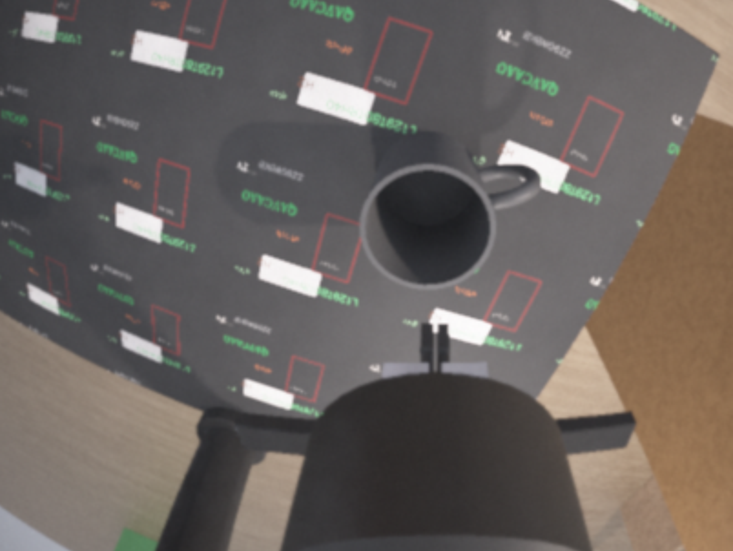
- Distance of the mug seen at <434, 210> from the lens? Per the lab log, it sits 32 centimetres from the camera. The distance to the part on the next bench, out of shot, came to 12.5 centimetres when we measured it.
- 32 centimetres
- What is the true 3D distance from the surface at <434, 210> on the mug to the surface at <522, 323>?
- approx. 13.3 centimetres
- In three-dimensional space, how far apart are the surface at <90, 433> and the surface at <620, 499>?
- approx. 234.2 centimetres
